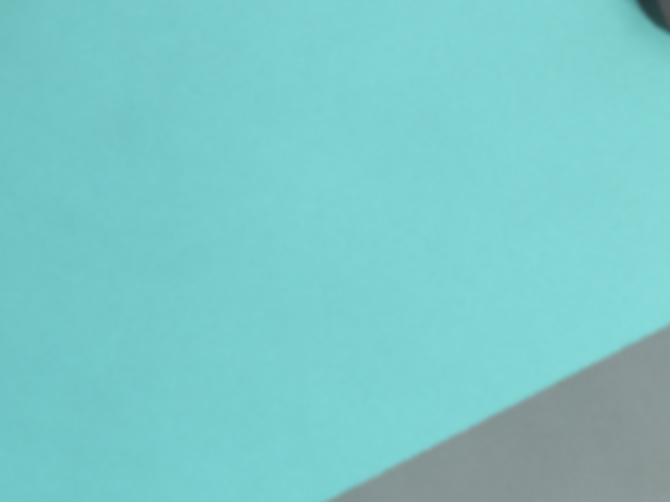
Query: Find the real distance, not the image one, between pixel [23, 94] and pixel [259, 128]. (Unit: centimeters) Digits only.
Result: 7.8
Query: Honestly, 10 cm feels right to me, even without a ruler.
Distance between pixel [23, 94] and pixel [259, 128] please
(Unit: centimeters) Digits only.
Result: 7.8
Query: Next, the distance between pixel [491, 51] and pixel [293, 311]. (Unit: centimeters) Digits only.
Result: 11.4
